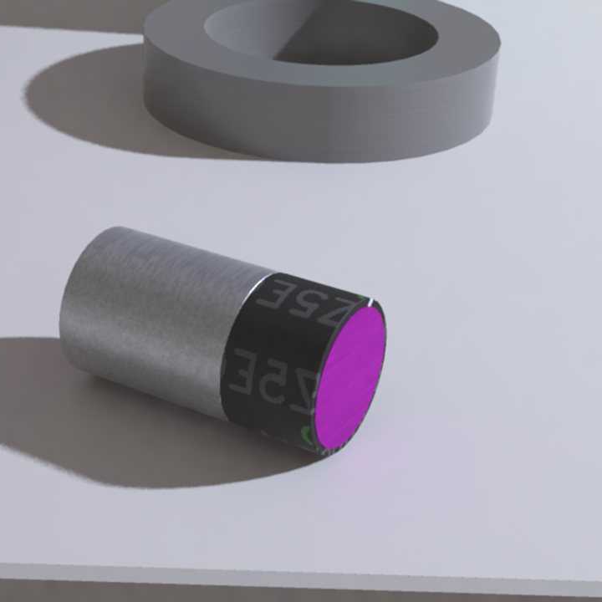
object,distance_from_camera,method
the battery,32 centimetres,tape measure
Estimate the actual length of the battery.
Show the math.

Depth ≈ 32.0 cm, as given
Opposite edges: (67, 283), (377, 386)
Apparent size = √((377 - 67)² + (386 - 283)²) = 327 px
Focal length ≈ 1520 px
Physical size = depth · apparent size / focal length = 32.0 · 327 / 1520 = 6.9 cm
